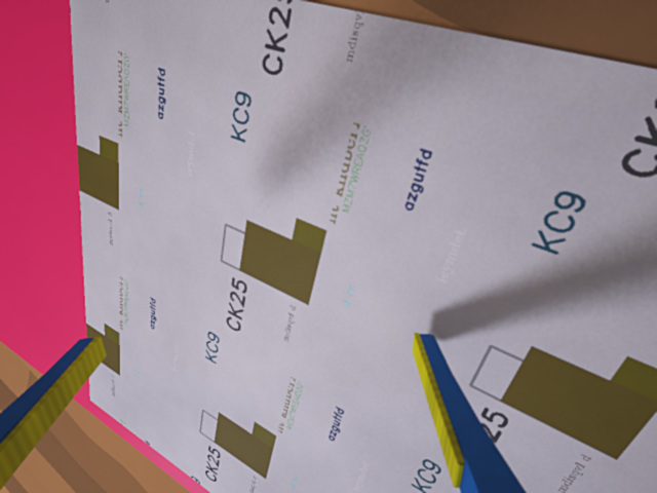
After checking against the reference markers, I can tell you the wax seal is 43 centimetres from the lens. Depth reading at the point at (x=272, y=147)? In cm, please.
12 centimetres.
